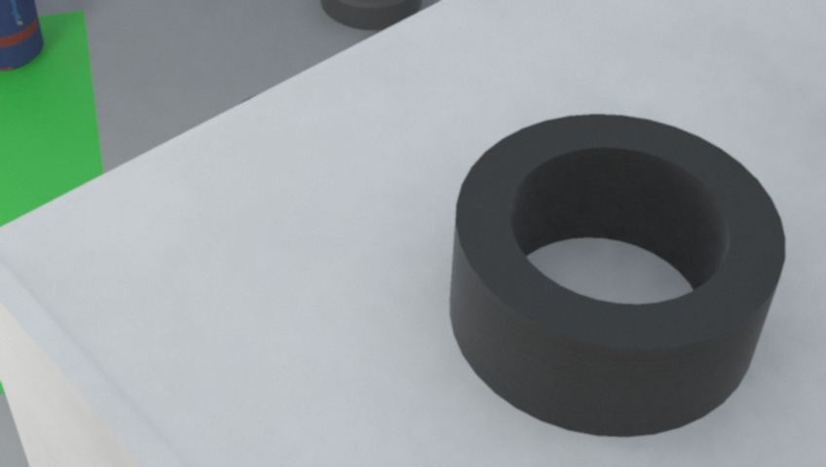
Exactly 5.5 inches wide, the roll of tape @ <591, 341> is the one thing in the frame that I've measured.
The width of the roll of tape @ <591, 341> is 5.5 inches.
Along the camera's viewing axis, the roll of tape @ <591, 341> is 20.8 inches out.
